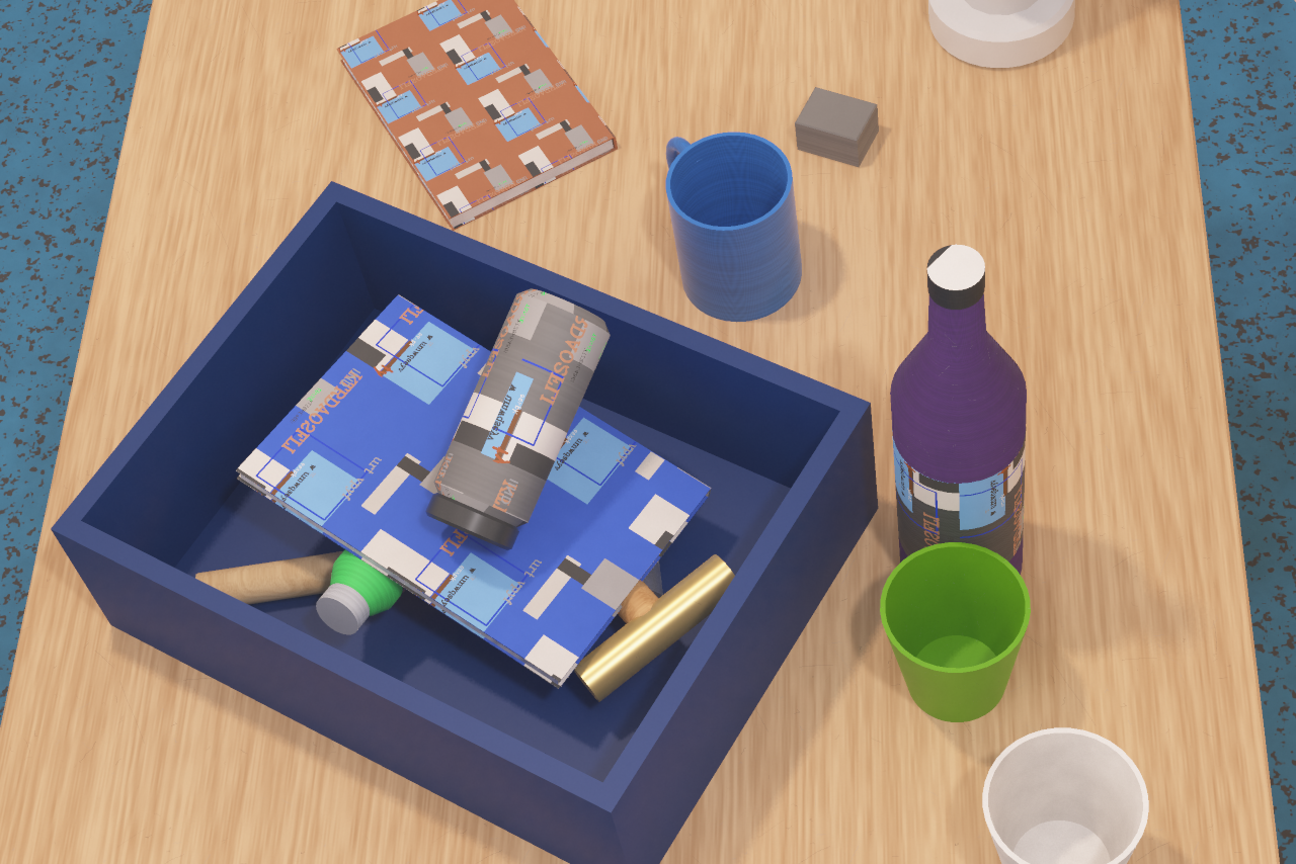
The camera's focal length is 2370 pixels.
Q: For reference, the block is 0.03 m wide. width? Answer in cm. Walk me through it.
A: True span = 3.0 cm (as stated)
Answer: 3.0 cm
